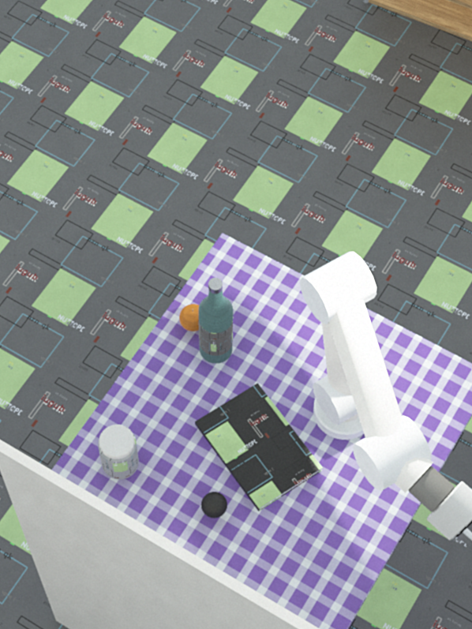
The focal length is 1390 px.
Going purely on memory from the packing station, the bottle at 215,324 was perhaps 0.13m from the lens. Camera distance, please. 3.01m
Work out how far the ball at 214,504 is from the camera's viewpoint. 2.95m
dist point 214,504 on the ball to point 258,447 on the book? 0.18m
